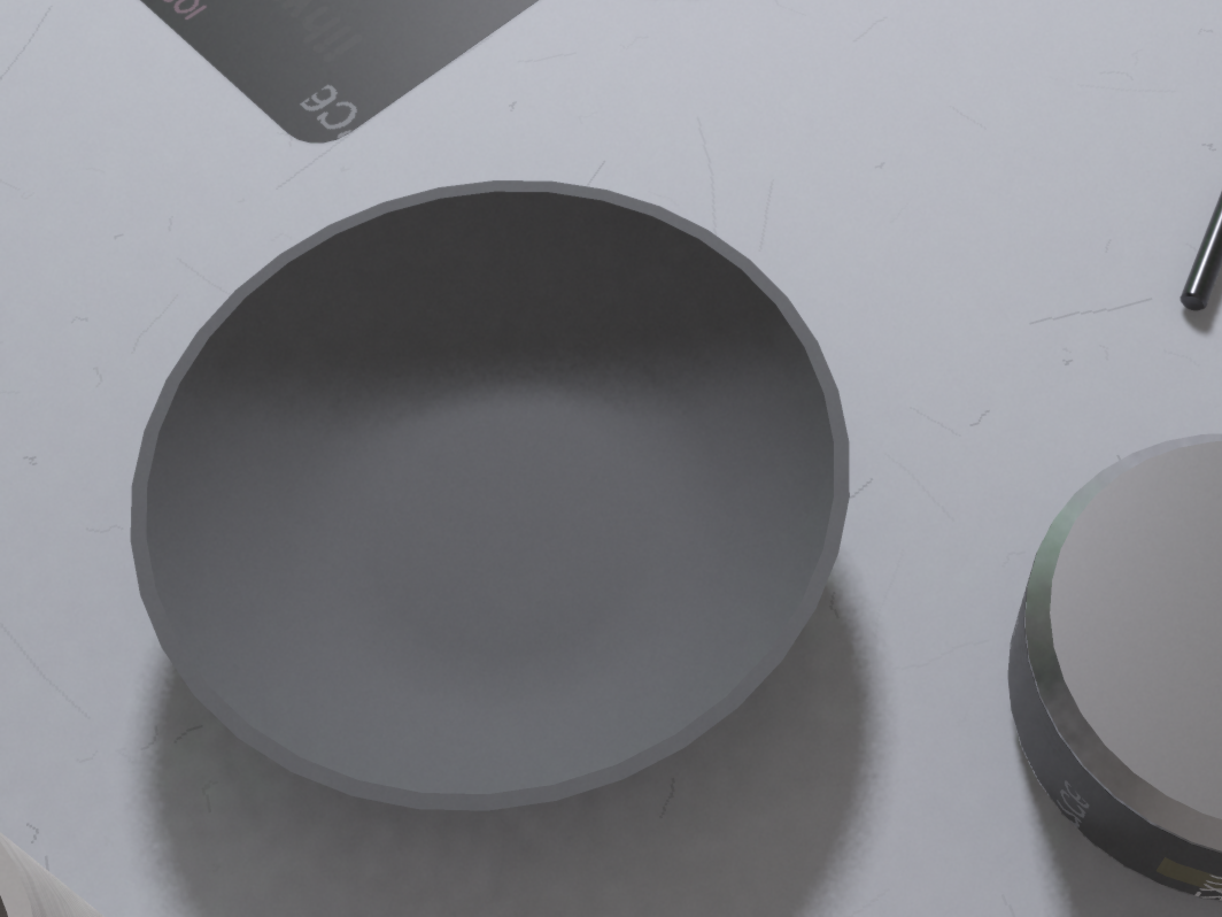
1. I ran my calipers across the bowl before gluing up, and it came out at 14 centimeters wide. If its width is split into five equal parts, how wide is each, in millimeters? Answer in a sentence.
That would be 28 mm.
